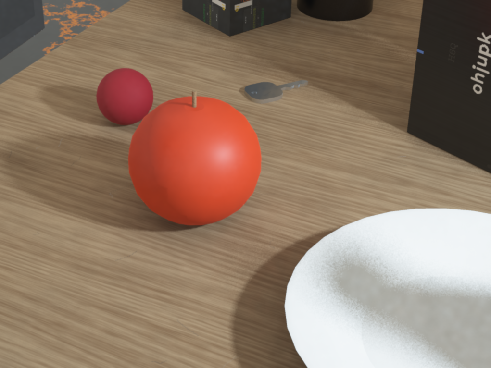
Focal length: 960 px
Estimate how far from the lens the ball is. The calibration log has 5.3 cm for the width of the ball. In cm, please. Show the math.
True size = 5.3 cm, as given
Edges: (96, 96), (153, 96)
Apparent size = 153 - 96 = 57 px
Distance from the camera = focal length * true size / apparent size = 960 * 5.3 / 57 = 89.3 cm
